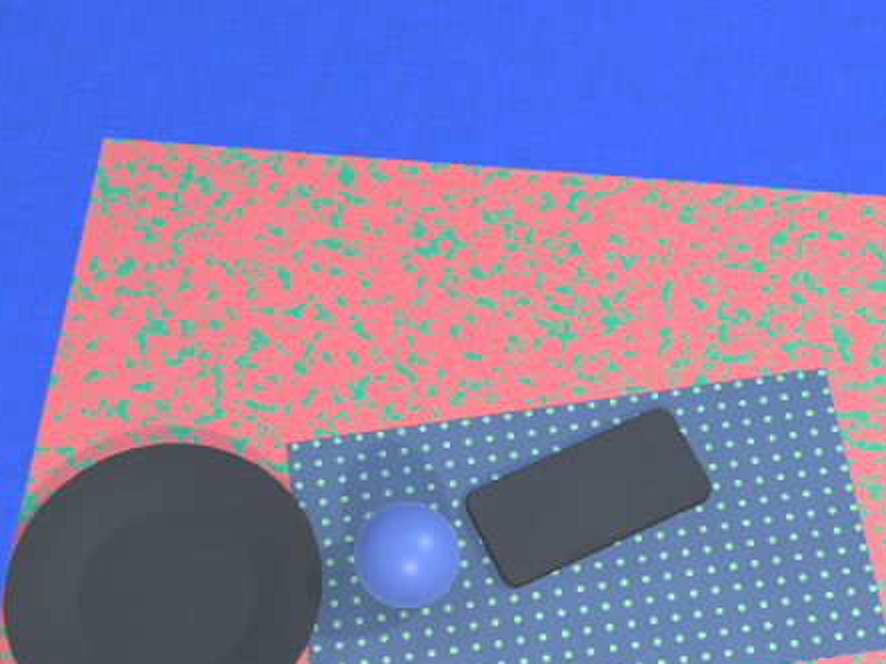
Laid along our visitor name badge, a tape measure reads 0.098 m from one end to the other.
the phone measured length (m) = 0.151
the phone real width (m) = 0.073
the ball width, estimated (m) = 0.064
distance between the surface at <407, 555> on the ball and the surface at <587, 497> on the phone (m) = 0.139
